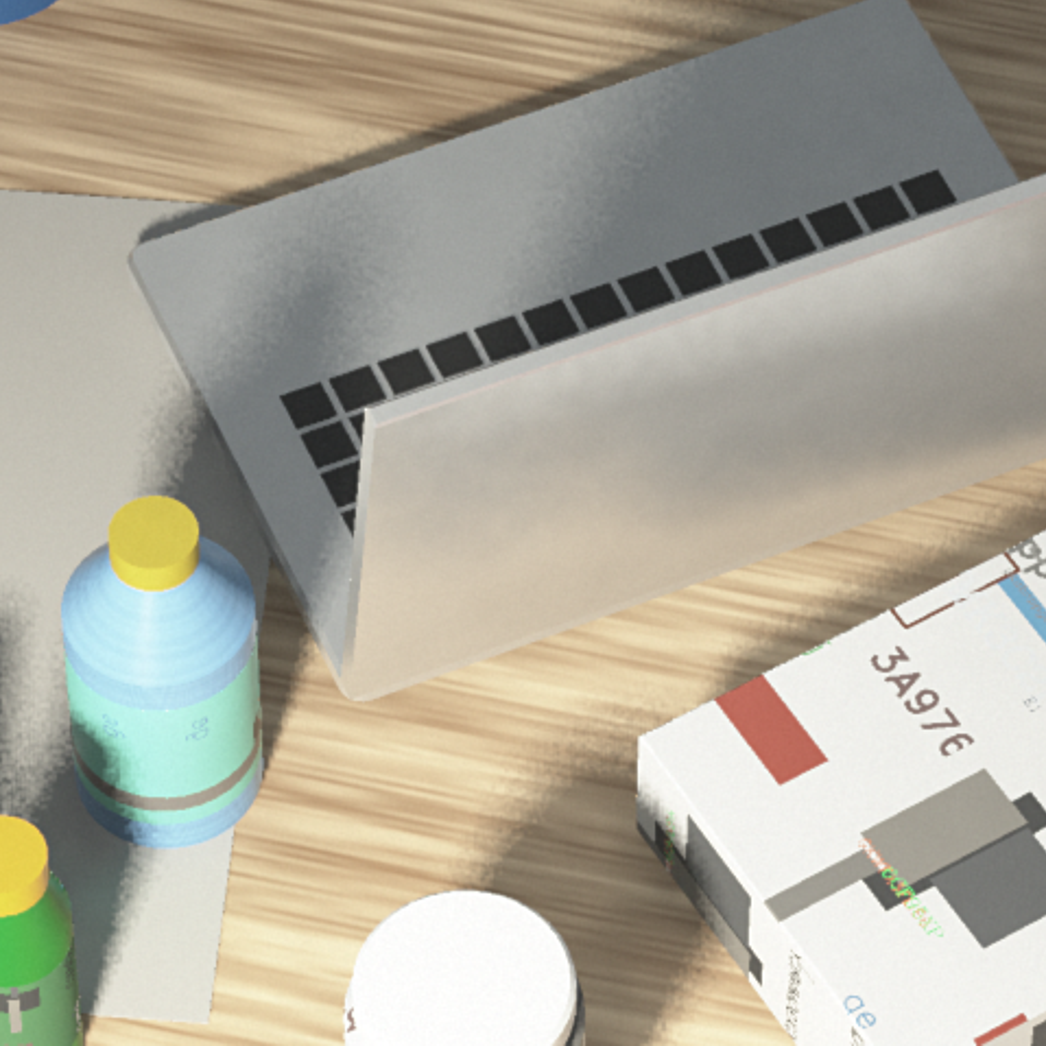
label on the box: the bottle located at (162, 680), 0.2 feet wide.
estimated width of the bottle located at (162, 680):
0.2 feet
